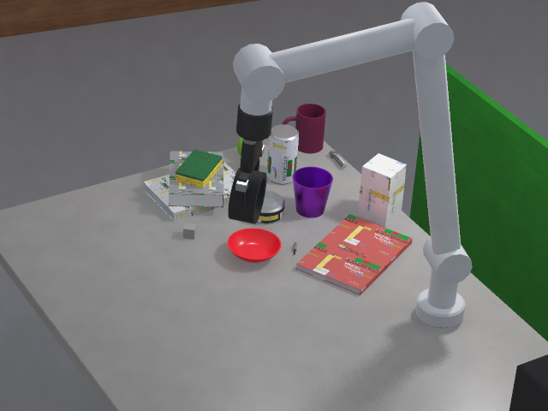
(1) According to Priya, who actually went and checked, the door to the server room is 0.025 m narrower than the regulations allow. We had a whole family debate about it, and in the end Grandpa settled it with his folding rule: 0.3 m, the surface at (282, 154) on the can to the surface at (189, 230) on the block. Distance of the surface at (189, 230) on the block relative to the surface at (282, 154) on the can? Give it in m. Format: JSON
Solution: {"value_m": 0.3}
